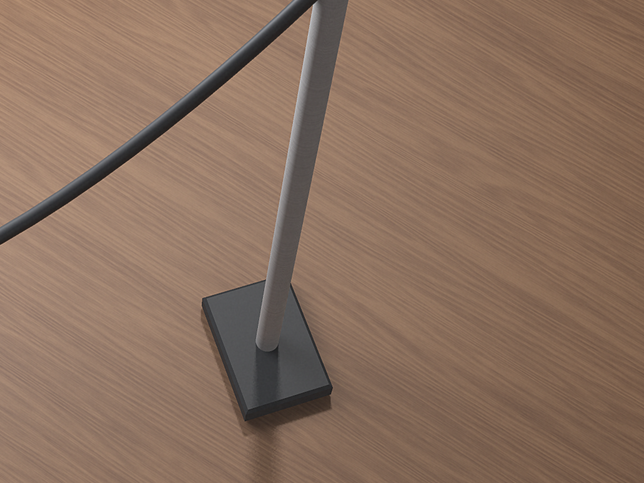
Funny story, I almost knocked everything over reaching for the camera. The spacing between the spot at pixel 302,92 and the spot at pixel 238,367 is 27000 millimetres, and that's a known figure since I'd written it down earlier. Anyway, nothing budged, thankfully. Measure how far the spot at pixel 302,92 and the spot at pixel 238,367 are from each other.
I think there's been a mix-up: it looks like 283 millimetres, not 27000 millimetres.
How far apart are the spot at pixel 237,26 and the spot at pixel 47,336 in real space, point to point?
roughly 261 millimetres
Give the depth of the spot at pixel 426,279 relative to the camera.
roughly 983 millimetres
